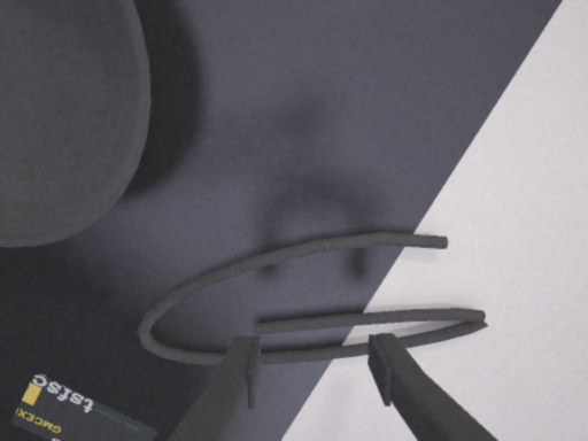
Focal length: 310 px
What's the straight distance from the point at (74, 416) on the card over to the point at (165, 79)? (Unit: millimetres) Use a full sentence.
Going straight from the point at (74, 416) on the card to the point at (165, 79) covers 221 mm.
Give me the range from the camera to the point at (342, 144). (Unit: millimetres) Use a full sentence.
The camera is separated from the point at (342, 144) by 138 mm.
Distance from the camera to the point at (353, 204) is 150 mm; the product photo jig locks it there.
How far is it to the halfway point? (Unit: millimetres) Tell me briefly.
That comes to 75 mm.
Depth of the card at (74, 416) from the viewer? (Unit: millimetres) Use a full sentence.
The camera sees the card at (74, 416) at a depth of 206 mm.
